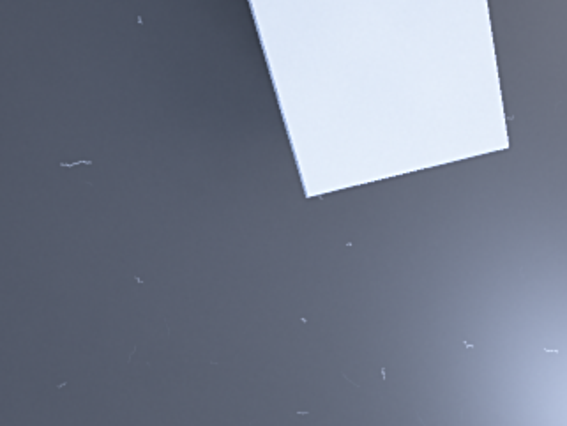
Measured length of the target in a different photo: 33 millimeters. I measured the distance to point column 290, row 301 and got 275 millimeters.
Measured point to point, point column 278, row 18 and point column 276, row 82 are 15 millimeters apart.
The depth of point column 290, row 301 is 275 millimeters.
